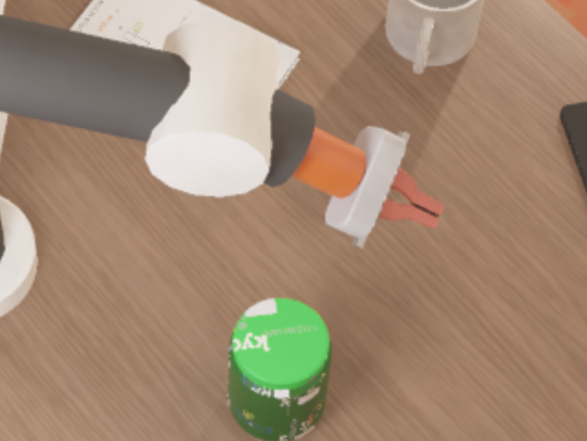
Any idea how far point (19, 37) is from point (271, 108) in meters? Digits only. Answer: 0.2
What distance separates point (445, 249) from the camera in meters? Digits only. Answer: 1.72
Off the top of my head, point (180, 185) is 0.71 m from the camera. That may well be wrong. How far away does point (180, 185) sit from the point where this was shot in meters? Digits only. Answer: 1.46
